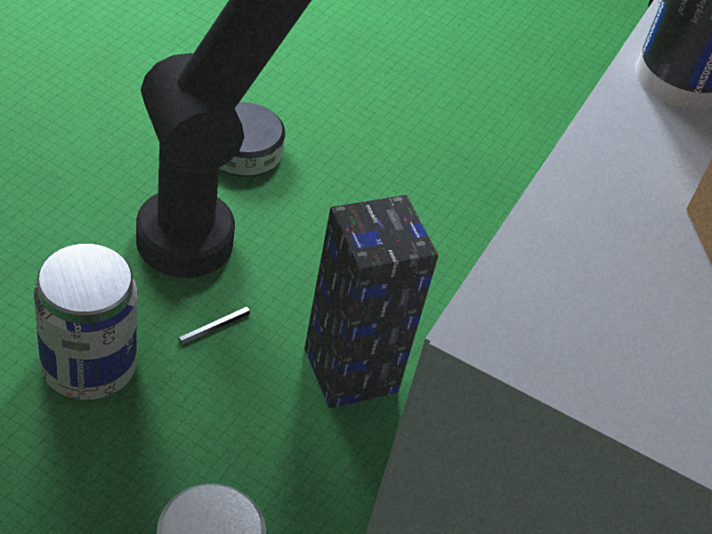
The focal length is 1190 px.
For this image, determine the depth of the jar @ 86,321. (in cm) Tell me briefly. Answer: Its depth is about 94.8 cm.
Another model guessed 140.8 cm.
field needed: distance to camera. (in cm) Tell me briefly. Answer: I'd estimate 94.8 cm.
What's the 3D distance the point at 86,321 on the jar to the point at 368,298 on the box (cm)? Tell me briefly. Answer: Somewhere around 22.6 cm.
